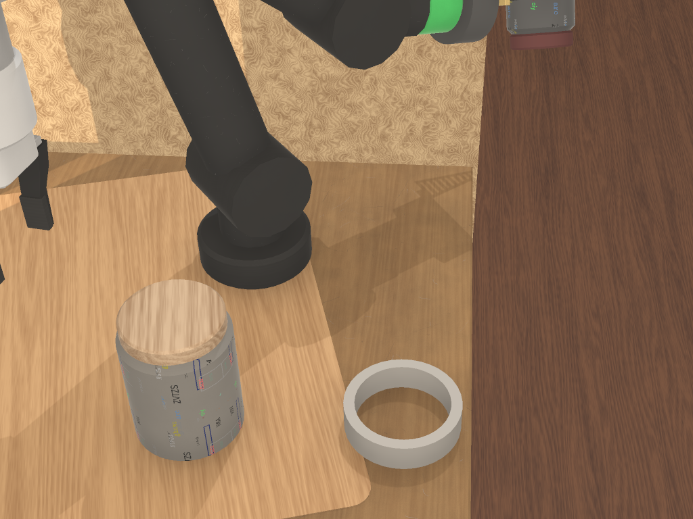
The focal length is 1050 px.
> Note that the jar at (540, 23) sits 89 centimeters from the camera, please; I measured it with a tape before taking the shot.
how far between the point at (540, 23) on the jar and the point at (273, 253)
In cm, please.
I get 30.1 centimeters.
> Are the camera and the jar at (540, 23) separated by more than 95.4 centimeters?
no
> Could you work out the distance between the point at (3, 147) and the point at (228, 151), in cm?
It comes to 23 centimeters.
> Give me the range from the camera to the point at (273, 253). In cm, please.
Depth: 84.4 centimeters.
